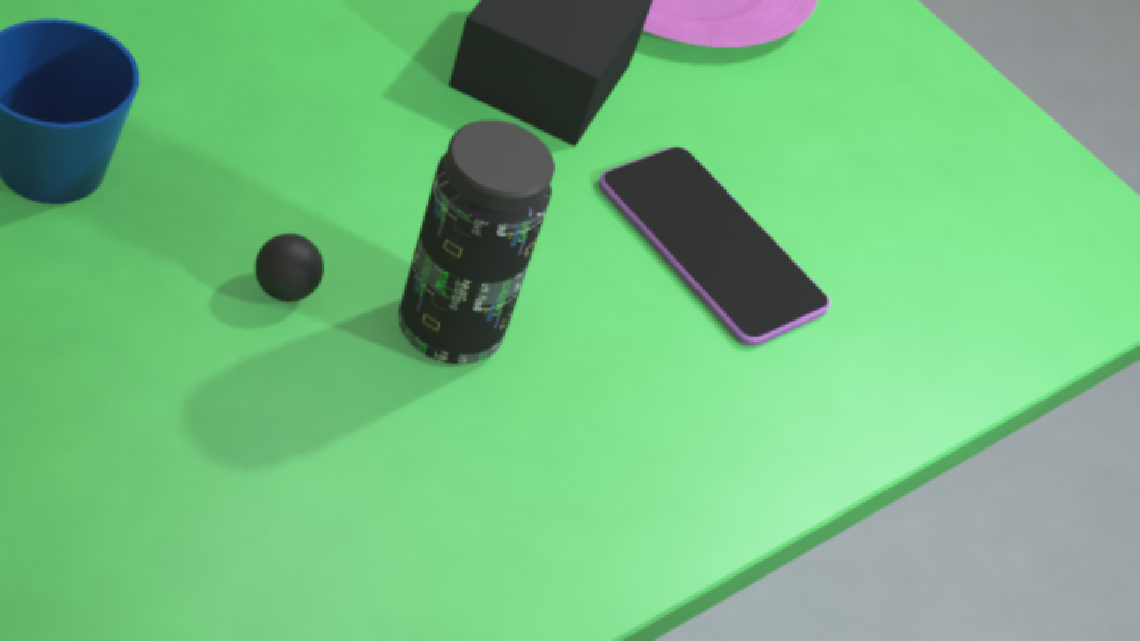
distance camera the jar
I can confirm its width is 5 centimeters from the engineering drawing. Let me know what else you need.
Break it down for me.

Actual size = 5.0 cm (as stated)
Edge pixels: (423, 224), (529, 260)
Size in the image = sqrt((529 - 423)**2 + (260 - 224)**2) = 112 px
Focal length ~ 1960 px
Depth = focal length * actual size / size in the image = 1960 * 5.0 / 112 = 87.5 cm
